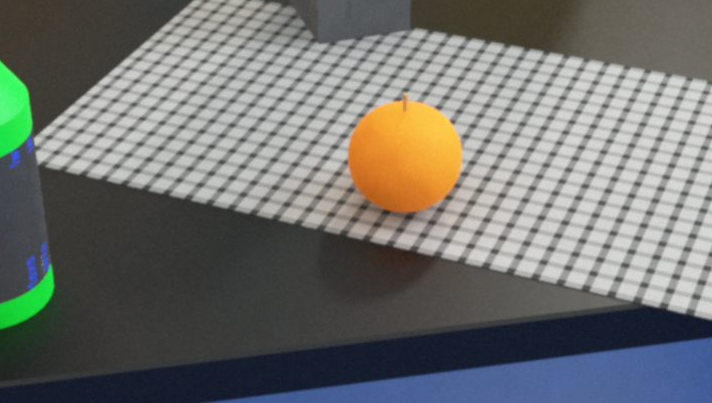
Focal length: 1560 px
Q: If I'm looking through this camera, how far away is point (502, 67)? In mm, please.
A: 1008 mm
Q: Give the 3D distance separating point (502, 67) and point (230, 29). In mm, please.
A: 189 mm
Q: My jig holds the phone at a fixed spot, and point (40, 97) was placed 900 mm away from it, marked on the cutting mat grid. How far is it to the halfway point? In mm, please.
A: 450 mm
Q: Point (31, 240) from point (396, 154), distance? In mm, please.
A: 180 mm
